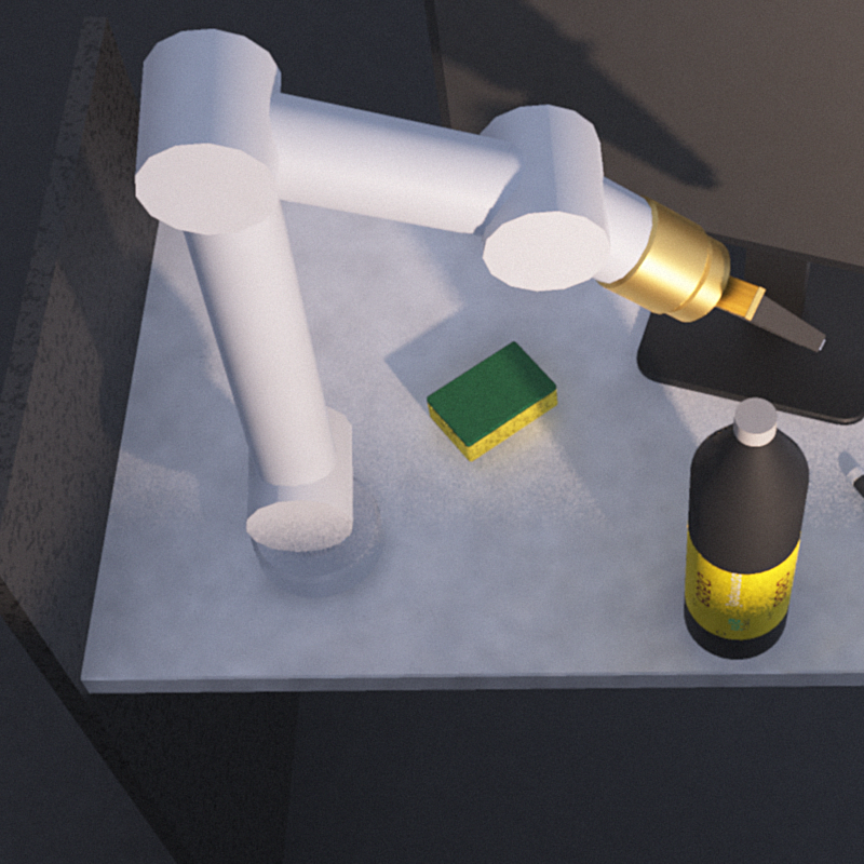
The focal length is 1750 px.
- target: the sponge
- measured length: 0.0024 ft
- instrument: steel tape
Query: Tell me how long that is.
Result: Roughly 0.3 ft. The 0.0024 ft figure must have the wrong number or unit.
